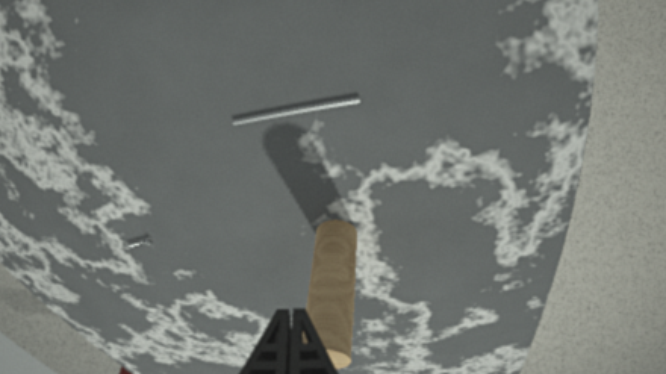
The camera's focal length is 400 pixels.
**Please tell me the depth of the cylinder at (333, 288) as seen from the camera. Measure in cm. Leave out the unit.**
19.5

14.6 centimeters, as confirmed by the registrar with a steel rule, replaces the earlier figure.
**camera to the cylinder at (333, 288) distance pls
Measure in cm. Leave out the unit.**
14.6

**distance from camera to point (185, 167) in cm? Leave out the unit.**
15.7

